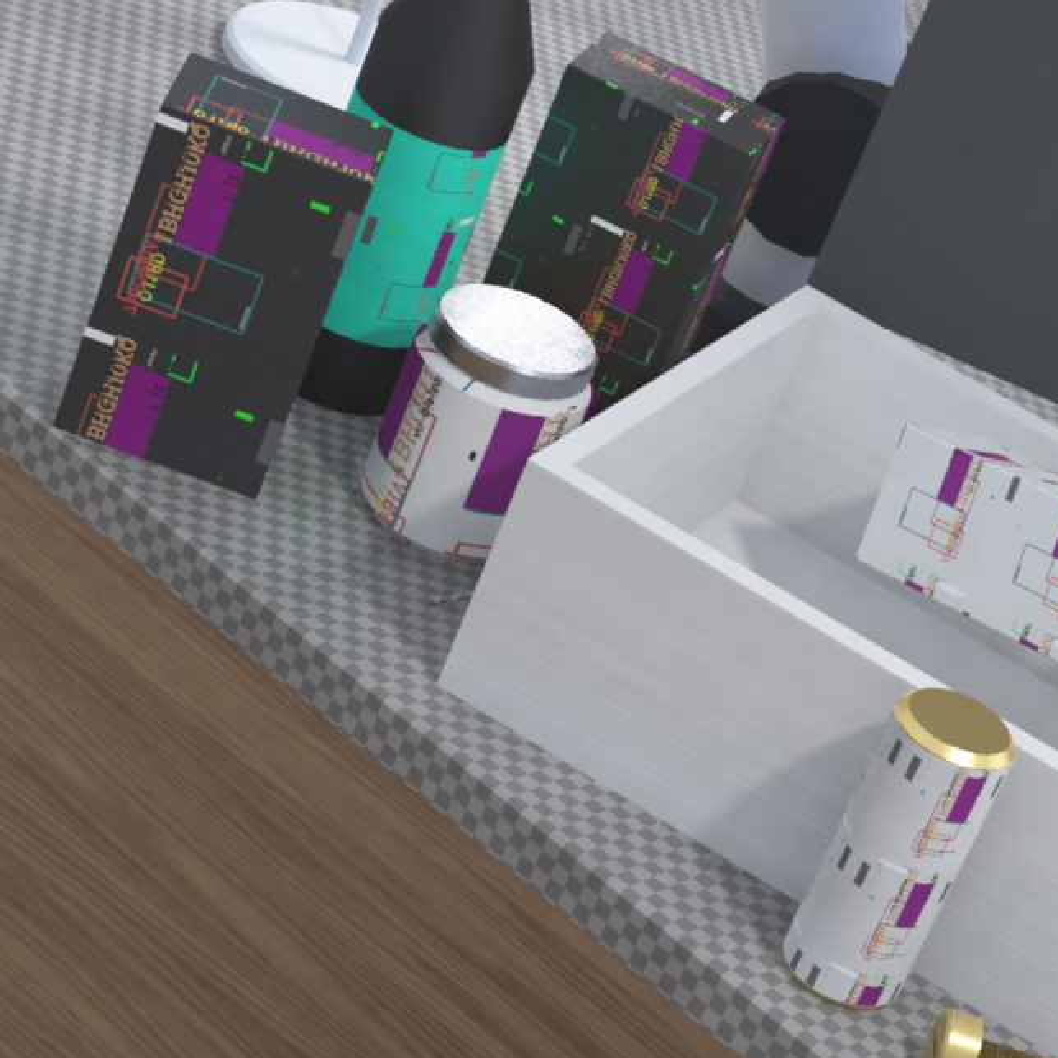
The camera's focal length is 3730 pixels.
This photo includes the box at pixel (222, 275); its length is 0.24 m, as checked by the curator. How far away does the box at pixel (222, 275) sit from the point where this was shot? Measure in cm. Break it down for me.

True size = 24.0 cm, as given
Edge pixels: (150, 460), (288, 89)
Size in the image = √((288 − 150)² + (460 − 89)²) = 396 px
Depth = focal length × true size / size in the image = 3730 × 24.0 / 396 = 226.1 cm
